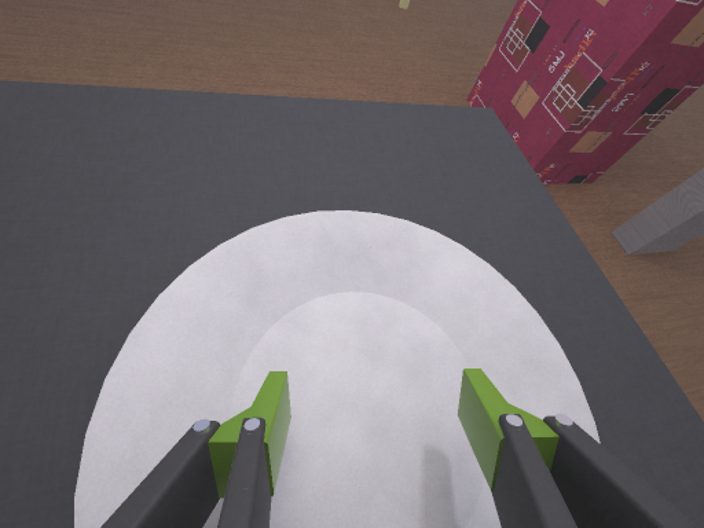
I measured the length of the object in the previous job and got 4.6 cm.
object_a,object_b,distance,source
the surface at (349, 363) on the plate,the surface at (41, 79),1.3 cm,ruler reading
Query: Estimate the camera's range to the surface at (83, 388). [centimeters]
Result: Looks like 13.5 cm.
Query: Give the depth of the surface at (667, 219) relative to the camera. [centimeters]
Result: The depth is 103.1 cm.
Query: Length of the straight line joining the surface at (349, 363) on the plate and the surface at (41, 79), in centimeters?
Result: 1.3 cm can't be right. It looks like about 152.3 cm.
